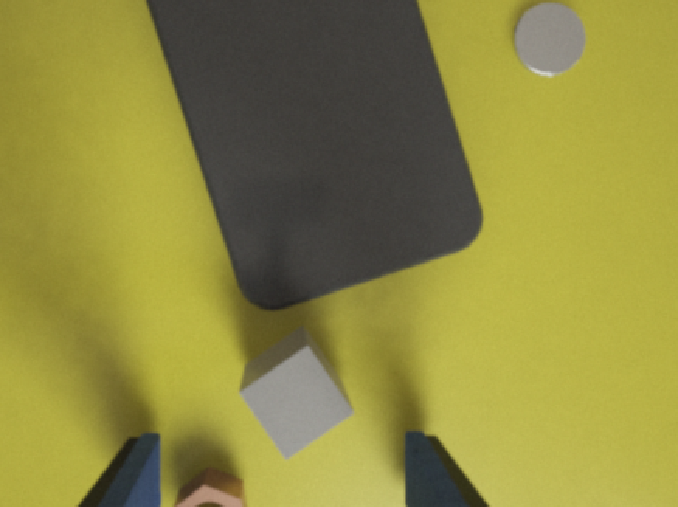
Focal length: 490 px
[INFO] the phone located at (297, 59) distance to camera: 5 in
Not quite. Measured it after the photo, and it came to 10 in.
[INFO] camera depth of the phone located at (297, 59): 10 in
